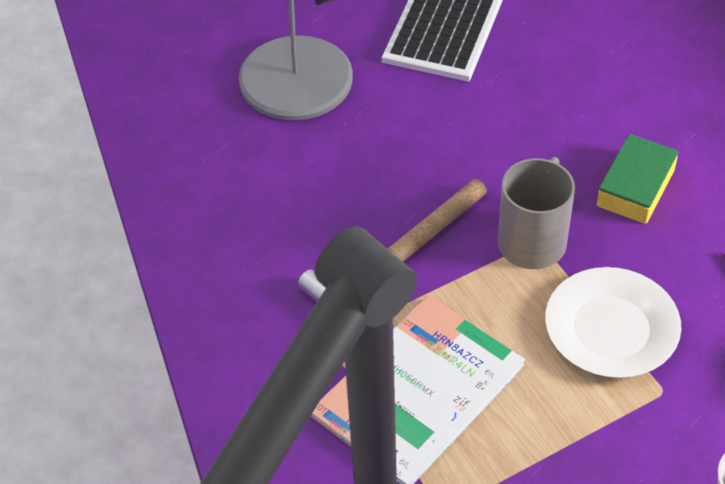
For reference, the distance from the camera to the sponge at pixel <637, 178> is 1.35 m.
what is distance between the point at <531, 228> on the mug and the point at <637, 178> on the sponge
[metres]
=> Around 0.14 m.
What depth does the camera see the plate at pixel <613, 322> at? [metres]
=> Around 1.28 m.
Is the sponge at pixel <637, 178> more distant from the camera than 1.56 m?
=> No.
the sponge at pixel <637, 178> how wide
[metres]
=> Around 0.06 m.
